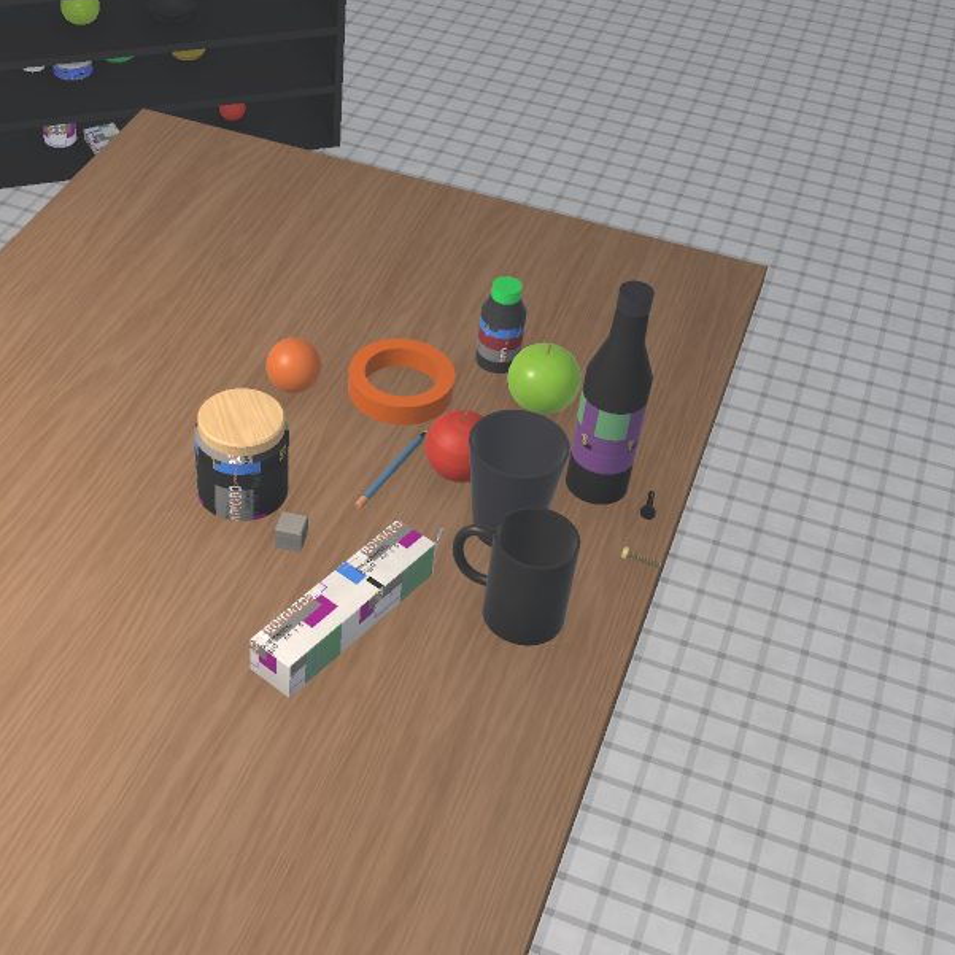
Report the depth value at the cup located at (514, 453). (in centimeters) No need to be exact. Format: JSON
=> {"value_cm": 141}
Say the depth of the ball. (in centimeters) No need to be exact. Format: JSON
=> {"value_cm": 151}
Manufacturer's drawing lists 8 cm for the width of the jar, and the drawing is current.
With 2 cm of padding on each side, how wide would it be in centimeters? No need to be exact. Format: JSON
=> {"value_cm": 12}
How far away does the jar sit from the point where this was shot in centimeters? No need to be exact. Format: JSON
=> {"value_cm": 130}
